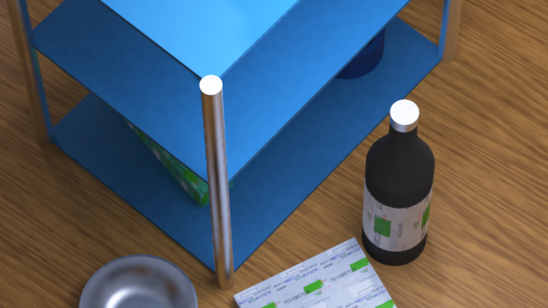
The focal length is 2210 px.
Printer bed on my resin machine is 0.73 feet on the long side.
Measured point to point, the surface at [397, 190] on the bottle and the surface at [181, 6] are 1.2 feet apart.
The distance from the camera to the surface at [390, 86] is 8.8 feet.
